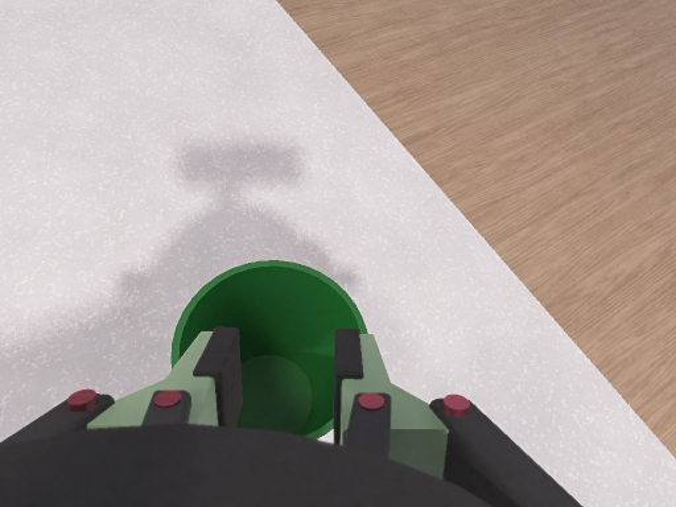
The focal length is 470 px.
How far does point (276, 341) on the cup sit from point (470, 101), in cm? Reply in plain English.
The Euclidean distance from point (276, 341) on the cup to point (470, 101) measures 155 cm.
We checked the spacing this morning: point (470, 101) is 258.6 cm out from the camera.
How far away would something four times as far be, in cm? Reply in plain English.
Going by the figure you gave, it's 1034.4 cm.
